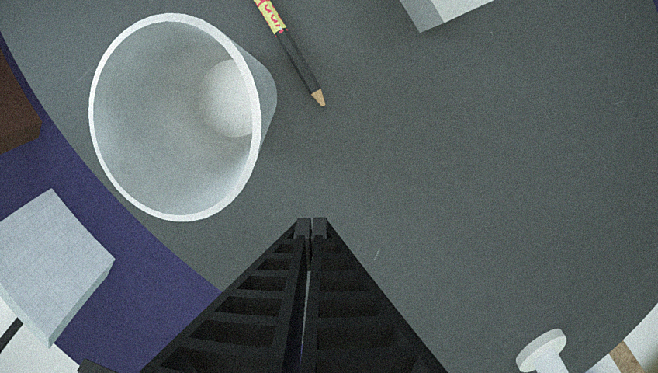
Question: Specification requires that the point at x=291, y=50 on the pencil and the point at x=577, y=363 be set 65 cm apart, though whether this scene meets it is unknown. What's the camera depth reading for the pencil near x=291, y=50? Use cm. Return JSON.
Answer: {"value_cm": 15.4}

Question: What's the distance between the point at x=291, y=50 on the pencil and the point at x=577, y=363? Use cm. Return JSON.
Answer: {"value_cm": 79.9}

